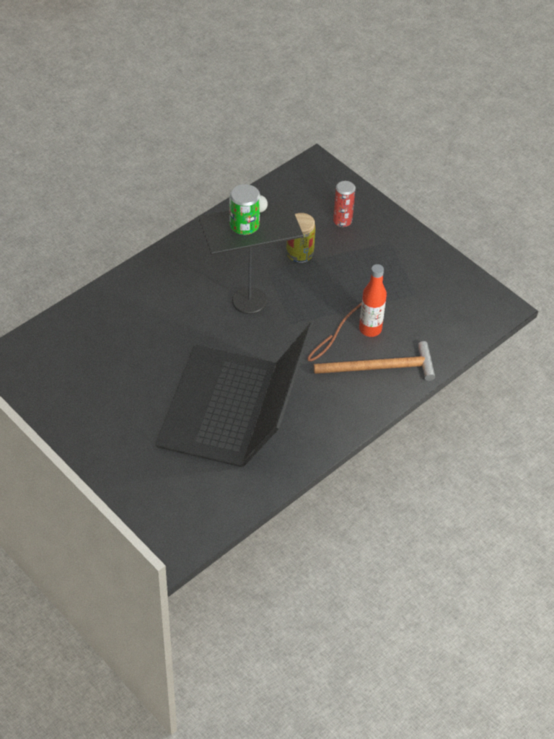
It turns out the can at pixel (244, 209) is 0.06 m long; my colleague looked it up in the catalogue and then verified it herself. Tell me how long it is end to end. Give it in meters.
0.06 m
